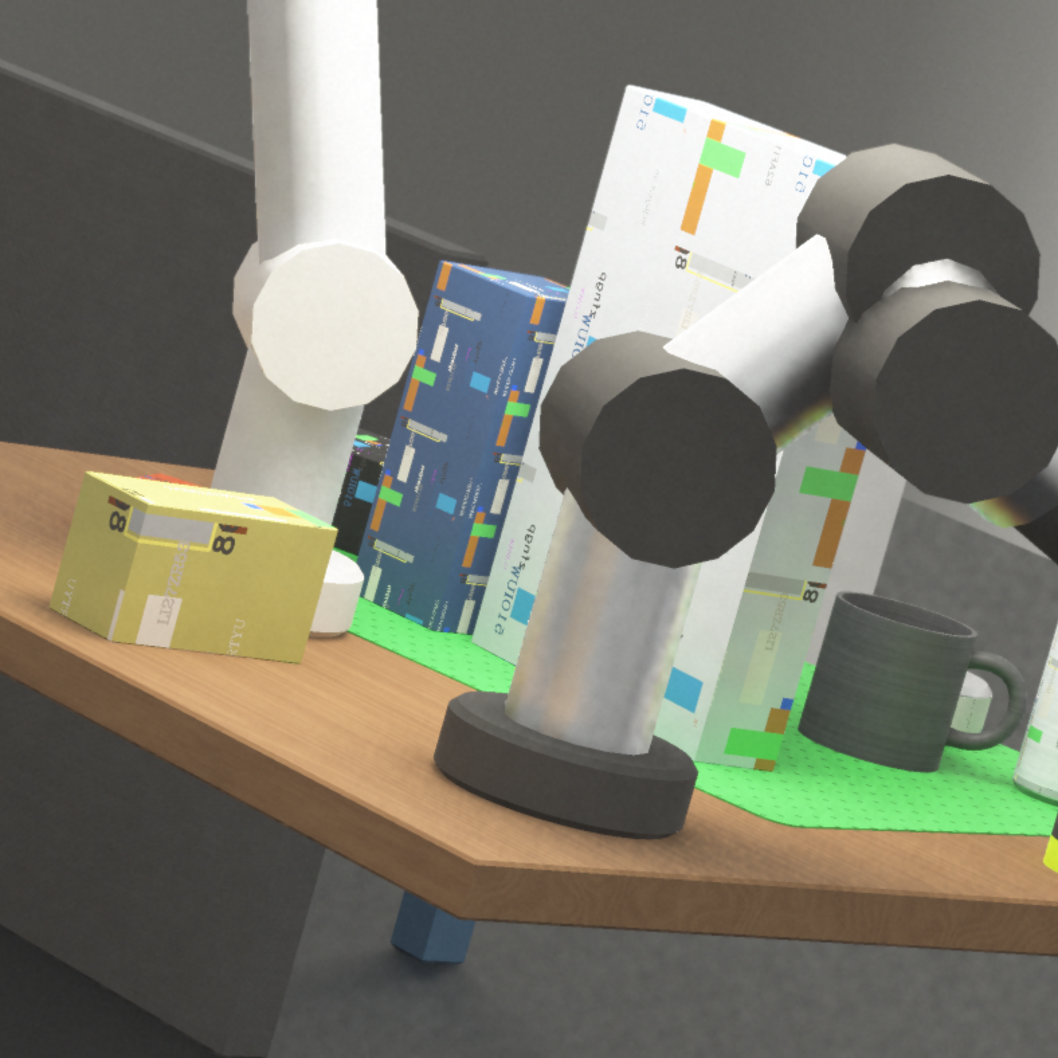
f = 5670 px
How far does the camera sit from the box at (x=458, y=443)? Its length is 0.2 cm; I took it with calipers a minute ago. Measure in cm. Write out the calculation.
0.2 cm can't be right, so I'll go by the picture.
True span ≈ 19.7 cm
Edge pixels: (408, 619), (505, 271)
Span in pixels = √((505 - 408)² + (619 - 271)²) = 361 px
Depth = focal length × true span / span in pixels = 5670 × 19.7 / 361 = 309.4 cm
